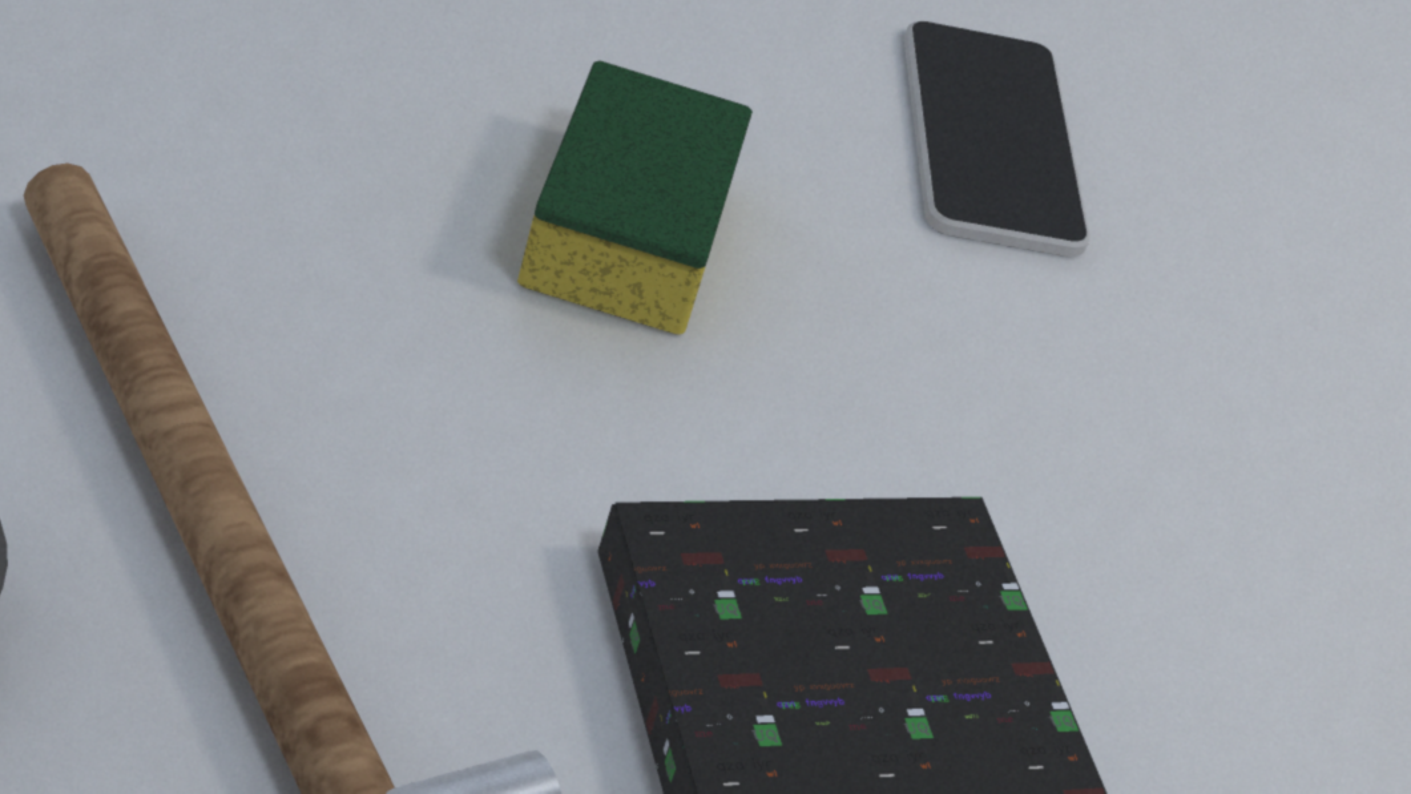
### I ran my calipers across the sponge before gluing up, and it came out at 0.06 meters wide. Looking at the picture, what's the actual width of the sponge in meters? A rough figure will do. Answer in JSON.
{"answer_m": 0.06}

